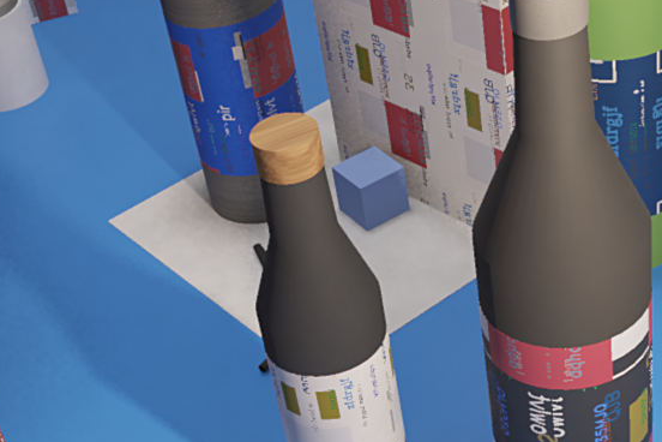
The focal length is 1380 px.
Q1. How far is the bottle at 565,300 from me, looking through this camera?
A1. 22.2 inches.

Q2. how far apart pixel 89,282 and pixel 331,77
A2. 8.4 inches.

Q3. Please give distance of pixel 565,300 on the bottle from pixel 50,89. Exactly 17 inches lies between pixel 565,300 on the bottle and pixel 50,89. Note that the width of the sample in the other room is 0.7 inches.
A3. 17 inches.

